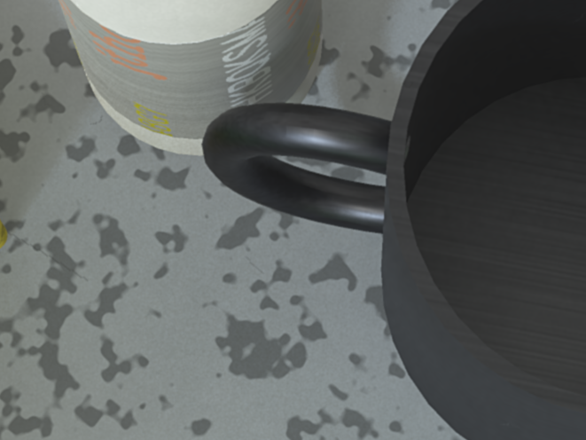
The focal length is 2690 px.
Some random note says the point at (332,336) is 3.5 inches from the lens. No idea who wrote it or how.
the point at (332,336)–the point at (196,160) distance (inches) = 1.9
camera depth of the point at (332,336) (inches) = 22.4
